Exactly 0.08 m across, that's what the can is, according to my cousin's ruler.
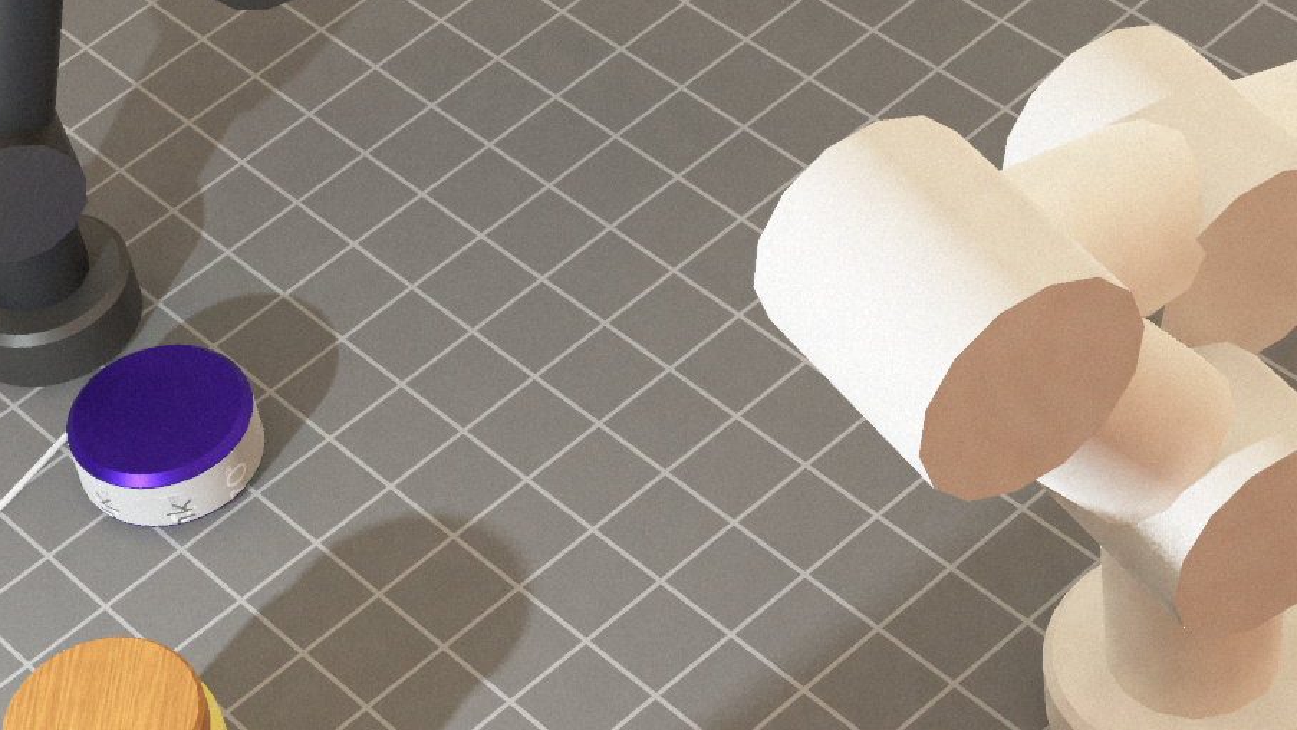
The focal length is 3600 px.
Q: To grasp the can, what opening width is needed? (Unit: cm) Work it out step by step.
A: Real span ≈ 8.0 cm (as stated)
No estimate is needed, so the answer is 8.0 cm.
